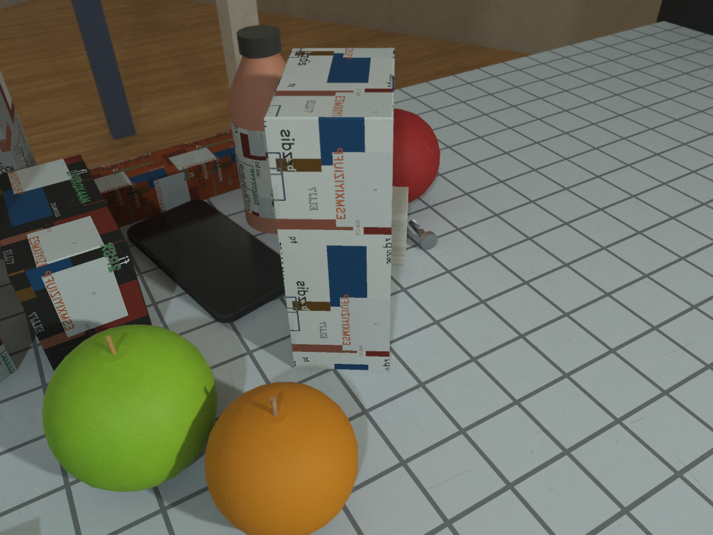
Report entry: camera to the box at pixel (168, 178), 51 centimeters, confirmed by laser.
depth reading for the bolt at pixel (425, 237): 46.7 centimeters
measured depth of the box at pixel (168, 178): 51 centimeters
